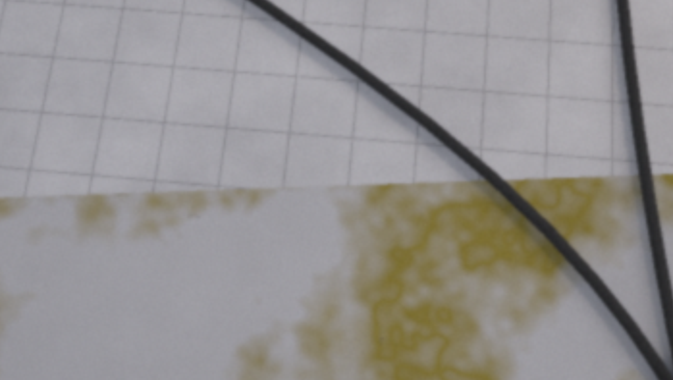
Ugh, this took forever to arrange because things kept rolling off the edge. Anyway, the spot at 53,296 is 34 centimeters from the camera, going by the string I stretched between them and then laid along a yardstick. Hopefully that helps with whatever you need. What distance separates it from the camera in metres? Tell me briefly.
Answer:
The camera is 0.34 m from the spot at 53,296.
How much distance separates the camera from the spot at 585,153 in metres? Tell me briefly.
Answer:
That's 0.366 m.
